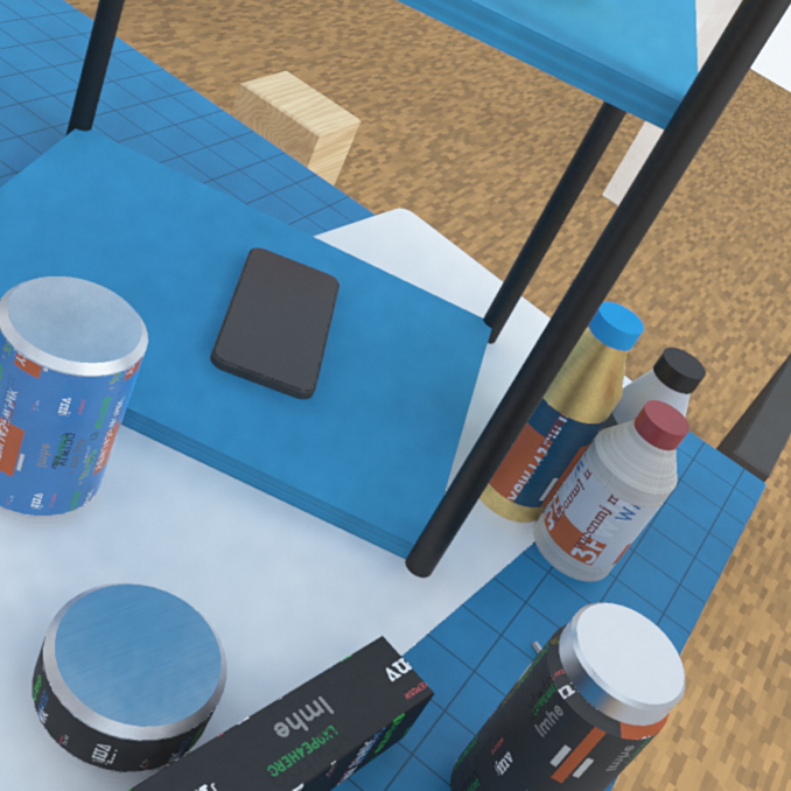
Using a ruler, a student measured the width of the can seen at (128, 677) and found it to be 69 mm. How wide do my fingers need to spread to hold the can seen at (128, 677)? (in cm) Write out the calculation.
Actual span = 6.9 cm (given)
No estimate is needed, so the answer is 6.9 cm.
